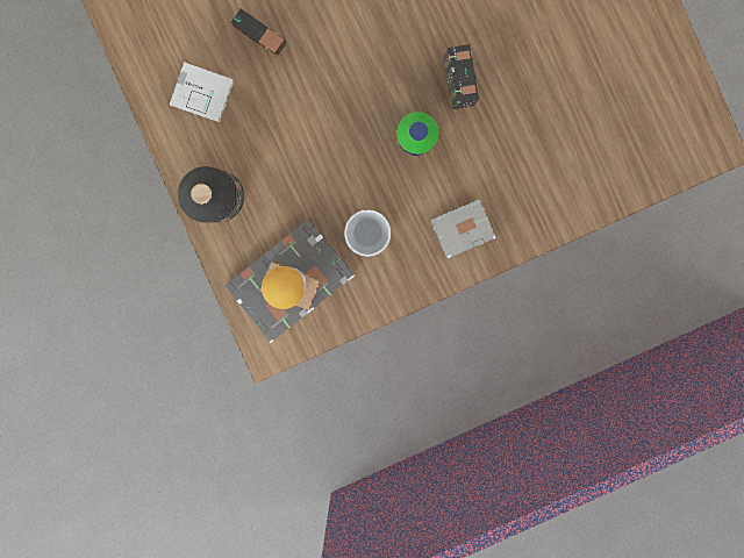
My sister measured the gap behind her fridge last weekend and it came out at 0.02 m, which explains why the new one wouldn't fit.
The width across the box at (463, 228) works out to 0.09 m.
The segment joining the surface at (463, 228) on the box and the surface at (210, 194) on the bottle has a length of 0.49 m.
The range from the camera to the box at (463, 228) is 3.05 m.
